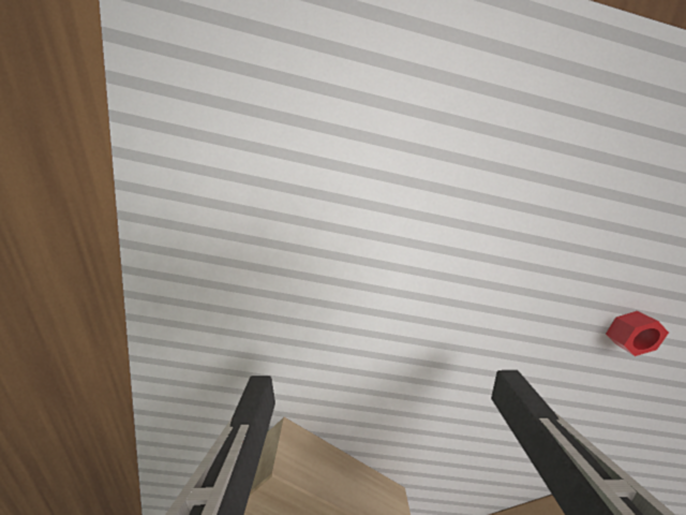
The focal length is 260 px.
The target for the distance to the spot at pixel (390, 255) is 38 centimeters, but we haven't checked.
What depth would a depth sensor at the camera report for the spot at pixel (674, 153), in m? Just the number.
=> 0.074
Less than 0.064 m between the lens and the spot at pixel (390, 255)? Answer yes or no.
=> No
